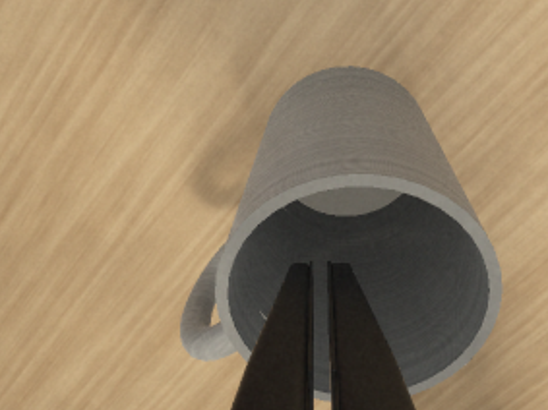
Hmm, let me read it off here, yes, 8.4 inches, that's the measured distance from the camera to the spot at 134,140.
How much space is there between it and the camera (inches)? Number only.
8.4
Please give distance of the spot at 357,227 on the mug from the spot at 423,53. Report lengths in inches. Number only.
3
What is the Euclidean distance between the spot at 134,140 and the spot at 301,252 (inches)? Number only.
3.4
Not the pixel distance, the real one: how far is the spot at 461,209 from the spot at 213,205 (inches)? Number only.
5.4
